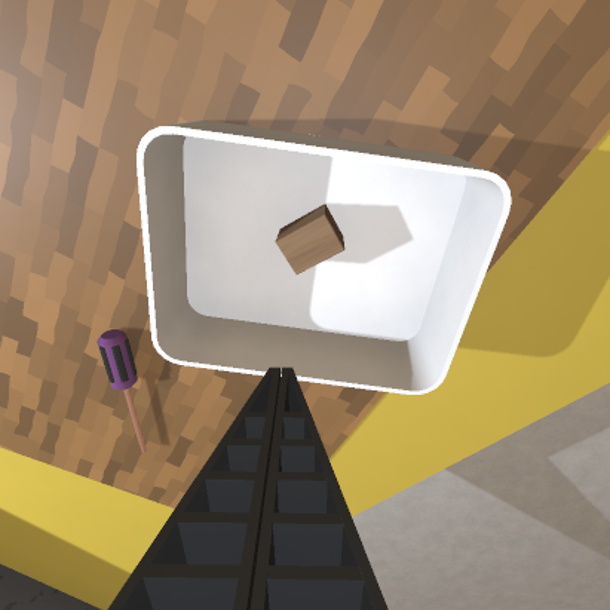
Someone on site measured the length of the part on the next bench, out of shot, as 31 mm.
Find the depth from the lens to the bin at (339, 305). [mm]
262 mm
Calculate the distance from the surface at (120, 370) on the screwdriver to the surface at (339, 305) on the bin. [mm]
169 mm
